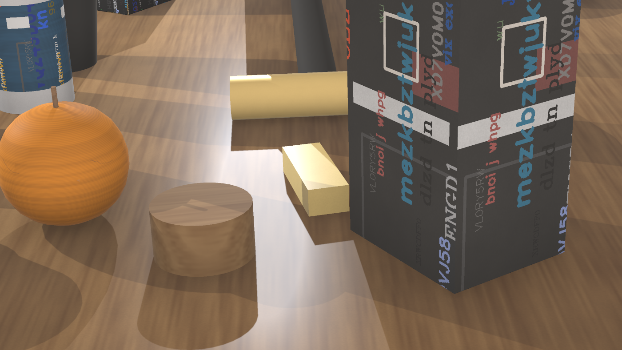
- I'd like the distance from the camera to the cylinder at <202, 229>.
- 47.3 cm
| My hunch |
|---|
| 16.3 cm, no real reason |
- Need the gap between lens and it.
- 47.3 cm
